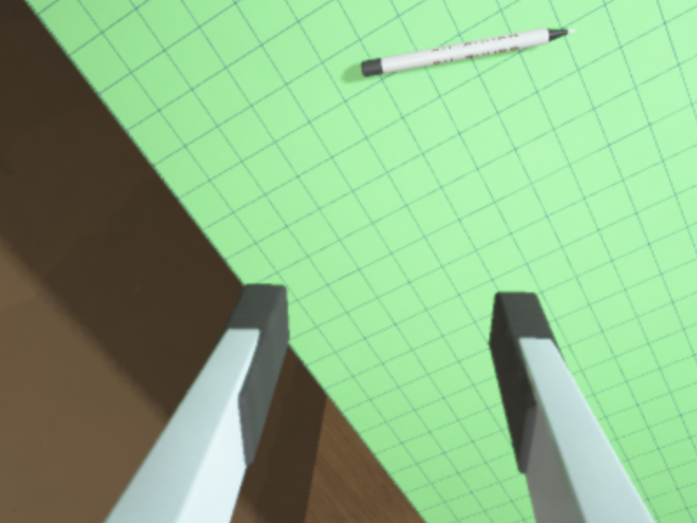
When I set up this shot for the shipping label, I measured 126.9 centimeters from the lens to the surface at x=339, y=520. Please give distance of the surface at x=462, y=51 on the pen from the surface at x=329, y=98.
Approx. 7.3 centimeters

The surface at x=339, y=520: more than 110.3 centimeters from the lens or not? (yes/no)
Yes

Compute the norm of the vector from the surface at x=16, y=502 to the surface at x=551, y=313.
Approx. 38.5 centimeters

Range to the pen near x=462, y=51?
Approx. 28.5 centimeters

